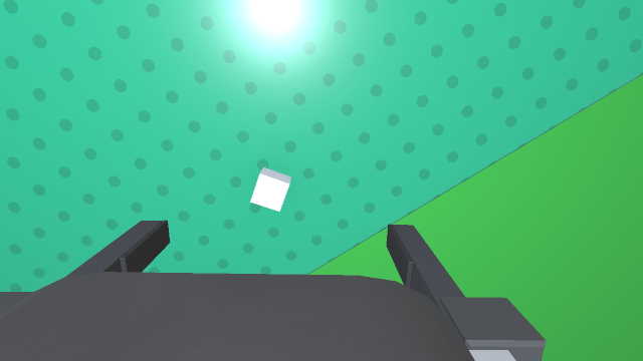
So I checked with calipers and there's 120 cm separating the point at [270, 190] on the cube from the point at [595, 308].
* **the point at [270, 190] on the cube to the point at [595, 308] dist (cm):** 120
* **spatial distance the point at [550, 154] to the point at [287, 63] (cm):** 88.2
